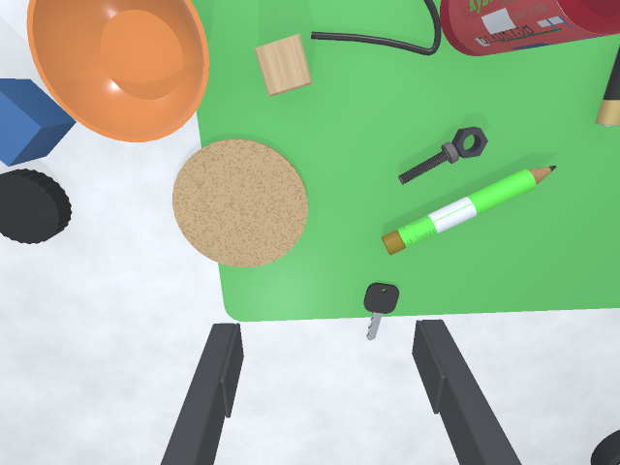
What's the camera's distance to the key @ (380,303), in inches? 12 in
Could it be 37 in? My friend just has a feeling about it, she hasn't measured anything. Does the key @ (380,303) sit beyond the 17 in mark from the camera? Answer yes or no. No
